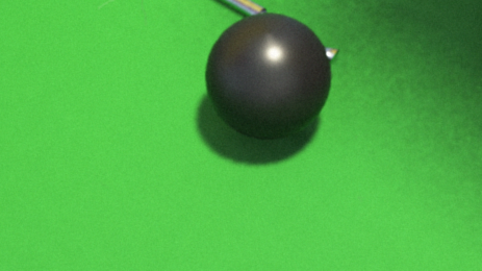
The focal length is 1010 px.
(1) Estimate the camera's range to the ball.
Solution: 42.5 centimetres
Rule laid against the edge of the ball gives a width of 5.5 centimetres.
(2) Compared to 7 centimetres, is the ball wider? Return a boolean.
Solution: false
